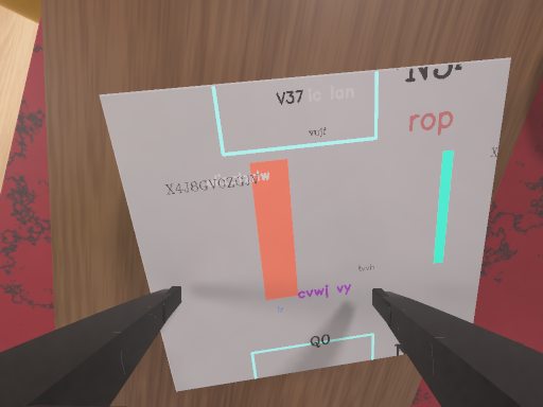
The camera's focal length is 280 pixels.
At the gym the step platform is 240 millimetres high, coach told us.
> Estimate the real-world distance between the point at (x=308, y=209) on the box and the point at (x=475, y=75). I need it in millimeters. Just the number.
97
